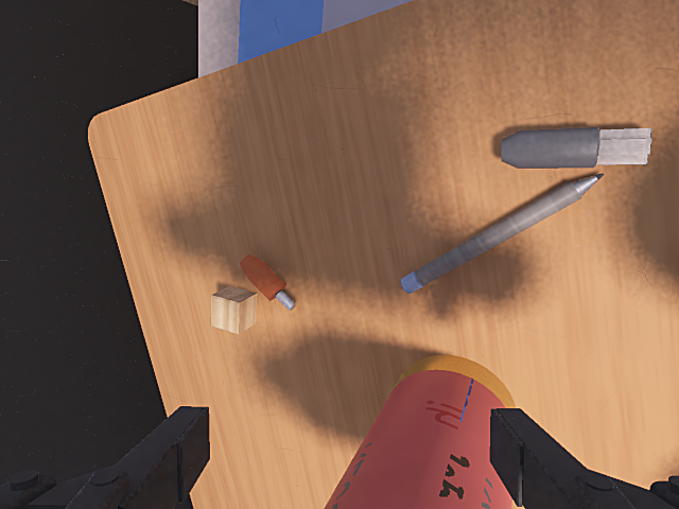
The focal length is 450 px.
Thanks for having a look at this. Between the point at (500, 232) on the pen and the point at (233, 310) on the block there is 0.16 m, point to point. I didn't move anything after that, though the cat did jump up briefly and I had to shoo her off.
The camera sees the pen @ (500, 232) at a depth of 0.215 m.
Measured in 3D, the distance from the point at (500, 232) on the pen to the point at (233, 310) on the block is 0.16 m.
